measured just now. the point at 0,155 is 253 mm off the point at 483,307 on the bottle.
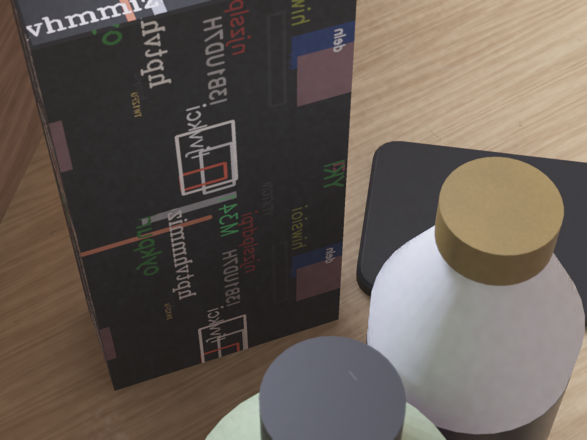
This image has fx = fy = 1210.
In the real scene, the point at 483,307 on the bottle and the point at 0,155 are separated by 253 mm, point to point.
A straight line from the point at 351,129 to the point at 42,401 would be 174 mm long.
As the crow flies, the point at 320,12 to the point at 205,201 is 77 mm.
